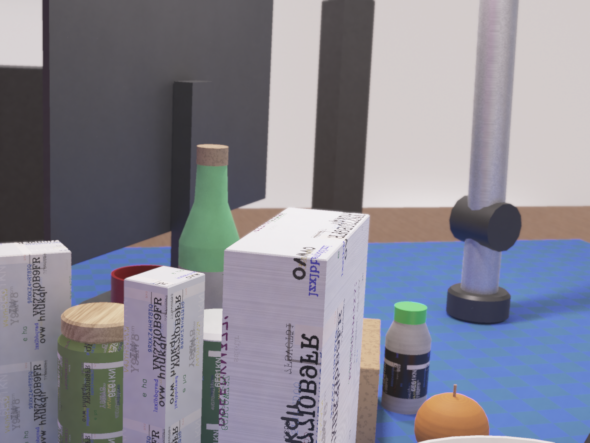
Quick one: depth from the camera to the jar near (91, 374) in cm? 65.2 cm
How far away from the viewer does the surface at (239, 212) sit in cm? 521 cm
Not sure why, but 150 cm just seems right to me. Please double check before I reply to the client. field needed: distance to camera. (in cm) 521 cm
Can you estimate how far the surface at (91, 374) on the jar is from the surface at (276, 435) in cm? 18.7 cm
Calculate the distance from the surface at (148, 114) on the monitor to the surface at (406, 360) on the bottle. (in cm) 42 cm
